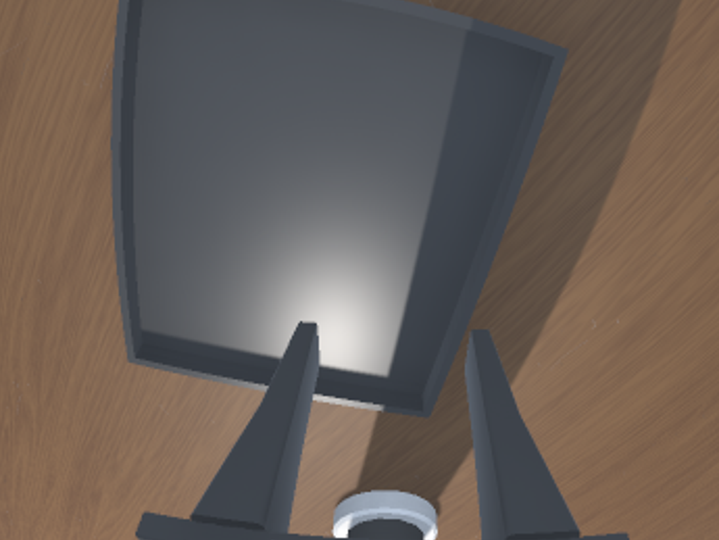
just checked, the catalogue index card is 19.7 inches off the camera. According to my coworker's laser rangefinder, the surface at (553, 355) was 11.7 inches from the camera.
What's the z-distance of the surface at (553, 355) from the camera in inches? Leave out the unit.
11.7
